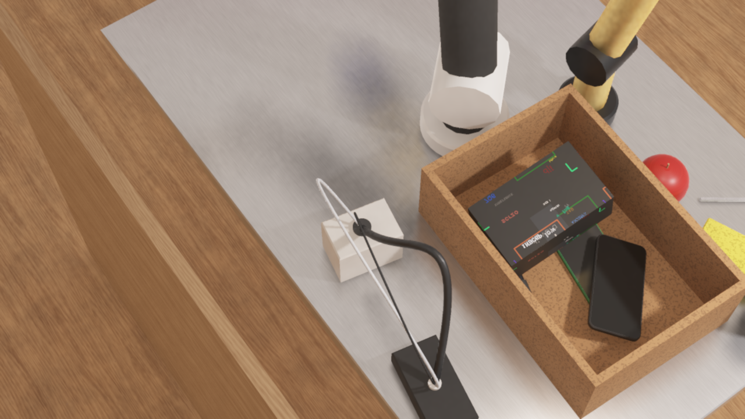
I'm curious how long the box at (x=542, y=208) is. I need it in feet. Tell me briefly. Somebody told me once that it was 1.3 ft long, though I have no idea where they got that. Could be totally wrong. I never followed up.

0.6 ft.

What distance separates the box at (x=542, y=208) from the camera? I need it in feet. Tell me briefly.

That's 5.1 ft.

